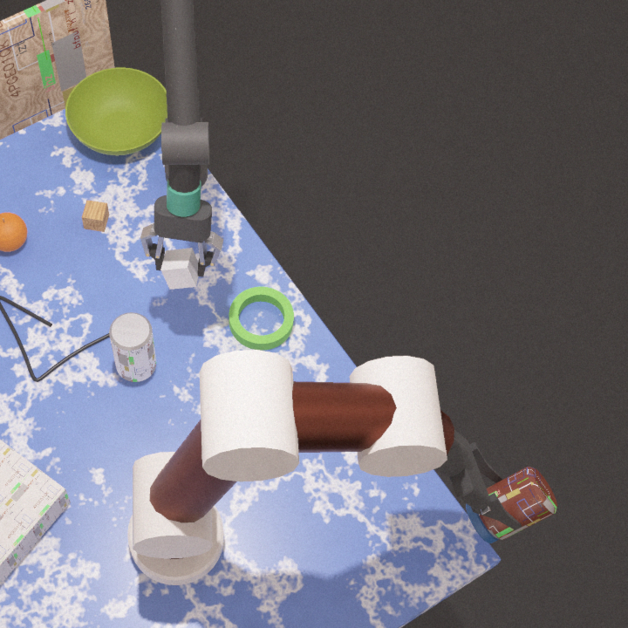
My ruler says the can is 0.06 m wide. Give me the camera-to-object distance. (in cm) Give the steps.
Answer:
Actual span ≈ 6.0 cm, as given
Opposite edges: (112, 351), (153, 343)
Span in pixels = sqrt((153 - 112)^2 + (351 - 343)^2) = 42 px
Focal length ≈ 1120 px
Distance = focal length * actual span / span in pixels = 1120 * 6.0 / 42 = 160.0 cm
